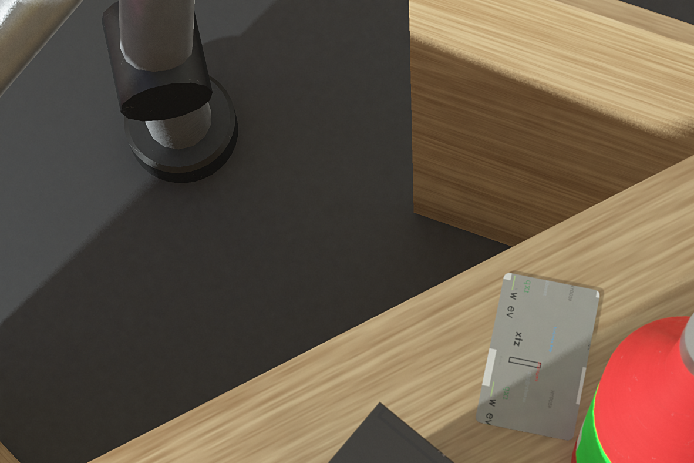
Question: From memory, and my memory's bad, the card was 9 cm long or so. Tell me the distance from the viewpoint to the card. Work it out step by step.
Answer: Real size ≈ 8.6 cm
Endpoints: (523, 431), (553, 282)
Size in pixels = √((553 - 523)² + (431 - 282)²) = 152 px
Focal length ≈ 1930 px
Distance = focal length × real size / size in pixels = 1930 × 8.6 / 152 = 109.2 cm
